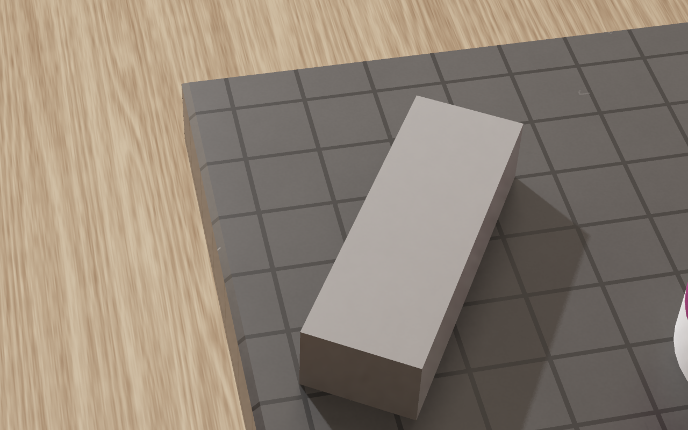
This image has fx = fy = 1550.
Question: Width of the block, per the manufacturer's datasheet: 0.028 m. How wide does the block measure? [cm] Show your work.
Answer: True size ≈ 2.8 cm (from the question)
No estimate is needed, so the answer is 2.8 cm.
